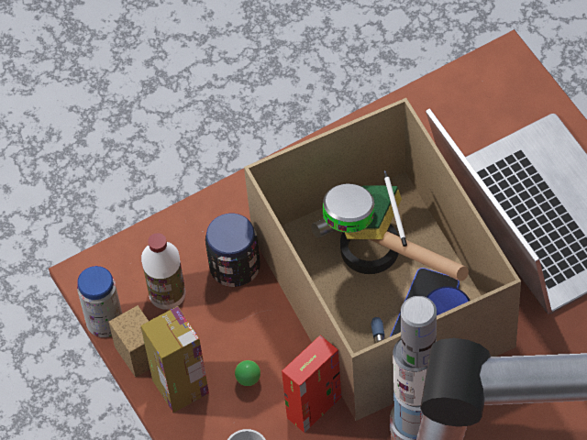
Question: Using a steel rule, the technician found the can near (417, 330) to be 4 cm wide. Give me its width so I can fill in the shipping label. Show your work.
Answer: True span ≈ 4.0 cm (given)
No estimate is needed, so the answer is 4.0 cm.
